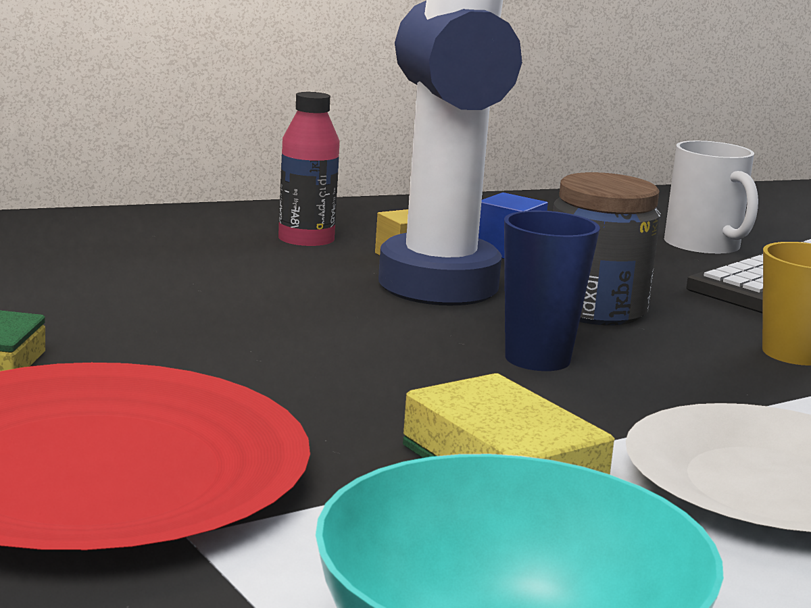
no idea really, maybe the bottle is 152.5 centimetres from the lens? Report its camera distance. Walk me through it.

True size ≈ 5.0 cm
Opposite edges: (281, 167), (338, 170)
Apparent size = √((338 − 281)² + (170 − 167)²) = 57 px
Focal length ≈ 1420 px
Distance = focal length × true size ÷ apparent size = 1420 × 5.0 ÷ 57 = 124.6 cm
